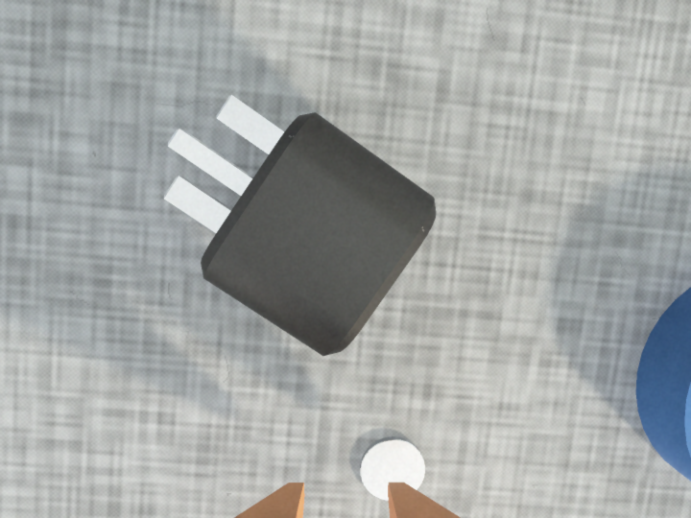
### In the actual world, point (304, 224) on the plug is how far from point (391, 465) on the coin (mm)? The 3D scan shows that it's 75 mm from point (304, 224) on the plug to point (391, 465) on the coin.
75

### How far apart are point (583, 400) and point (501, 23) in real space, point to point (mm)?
95

